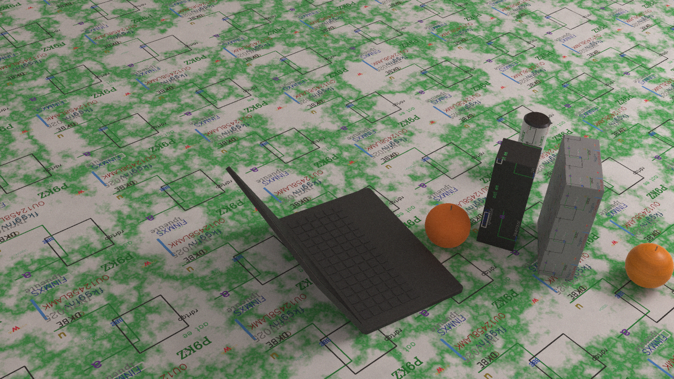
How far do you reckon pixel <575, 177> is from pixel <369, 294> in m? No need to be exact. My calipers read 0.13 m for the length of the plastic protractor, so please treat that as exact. Around 0.4 m
